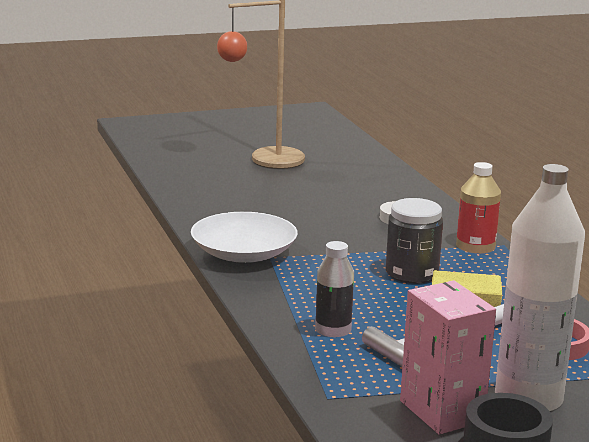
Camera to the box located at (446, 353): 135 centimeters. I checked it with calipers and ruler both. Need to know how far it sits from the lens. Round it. 135 centimeters
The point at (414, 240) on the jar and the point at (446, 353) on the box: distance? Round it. 42 centimeters
